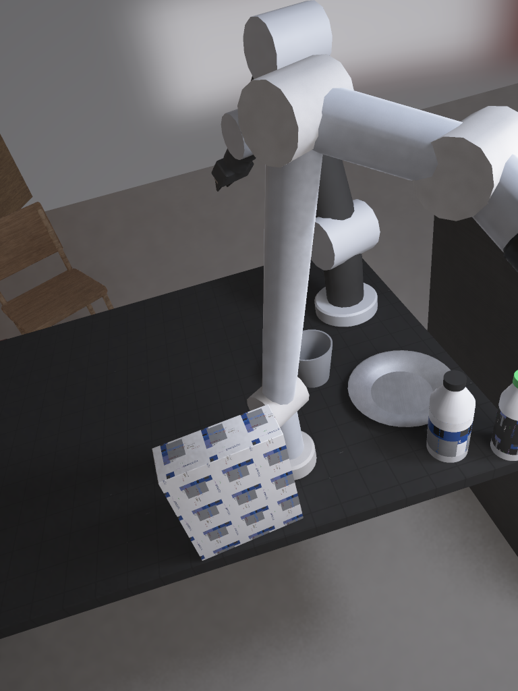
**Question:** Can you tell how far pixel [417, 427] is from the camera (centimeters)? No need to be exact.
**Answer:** 78 centimeters.

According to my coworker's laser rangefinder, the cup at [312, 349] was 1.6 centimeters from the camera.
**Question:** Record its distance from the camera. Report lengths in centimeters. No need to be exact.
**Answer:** Roughly 92 centimeters. The 1.6 centimeters figure must have the wrong number or unit.

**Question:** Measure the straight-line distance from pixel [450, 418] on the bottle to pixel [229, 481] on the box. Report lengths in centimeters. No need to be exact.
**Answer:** 33 centimeters.

